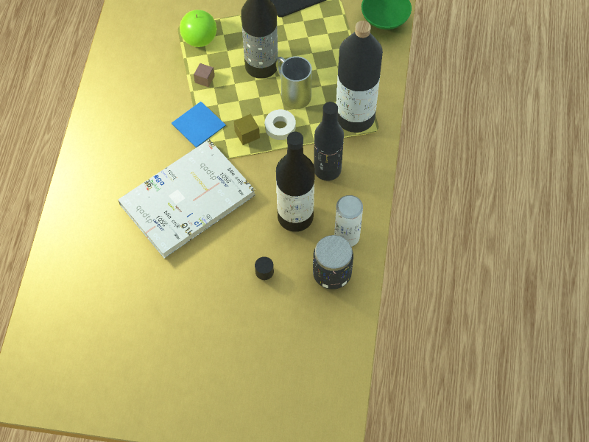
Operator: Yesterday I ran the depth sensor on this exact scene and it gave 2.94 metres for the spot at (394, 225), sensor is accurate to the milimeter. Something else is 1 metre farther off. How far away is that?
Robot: Going by the figure you gave, it's 3.94 metres.
